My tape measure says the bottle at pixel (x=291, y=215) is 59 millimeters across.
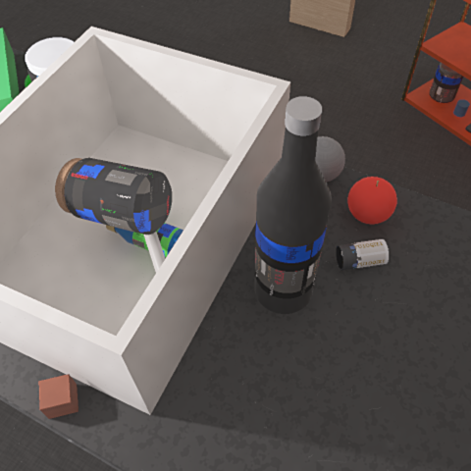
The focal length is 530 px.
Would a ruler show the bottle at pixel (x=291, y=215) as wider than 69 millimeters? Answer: no
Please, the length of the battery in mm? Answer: 54 millimeters
